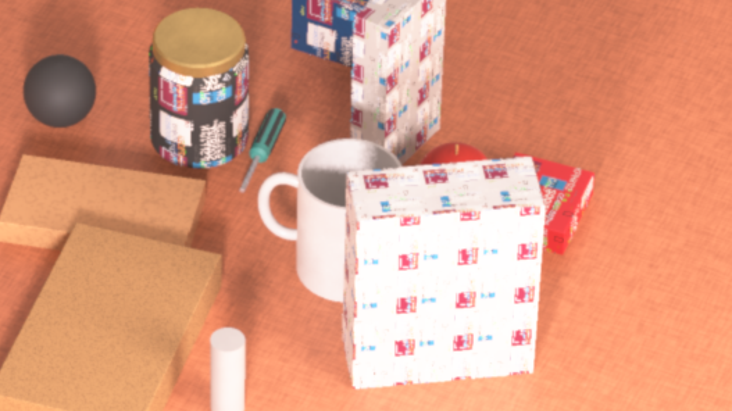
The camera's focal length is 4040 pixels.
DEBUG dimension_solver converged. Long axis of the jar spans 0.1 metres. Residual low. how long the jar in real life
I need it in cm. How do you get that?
Physical span ≈ 10.0 cm, as given
Answer: 10.0 cm
